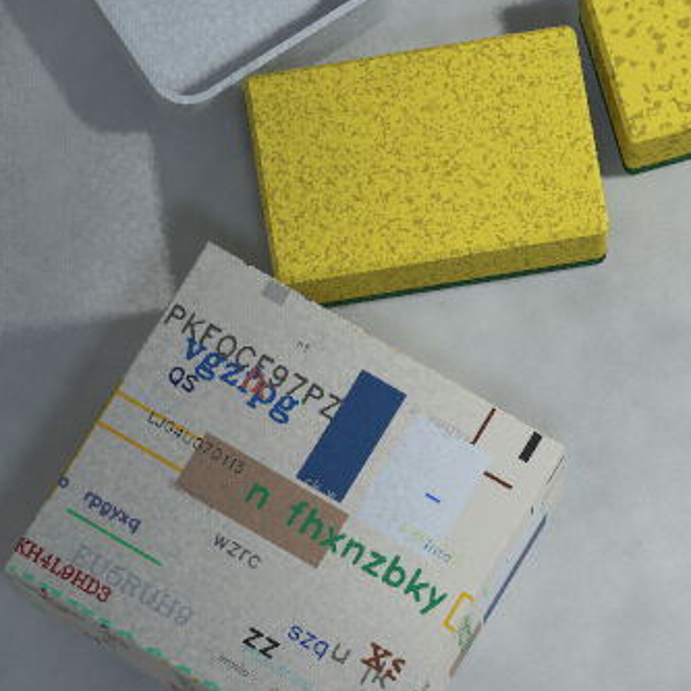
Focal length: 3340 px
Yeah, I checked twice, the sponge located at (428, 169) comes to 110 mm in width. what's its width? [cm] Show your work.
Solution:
True size = 11.0 cm (from the question)
Answer: 11.0 cm
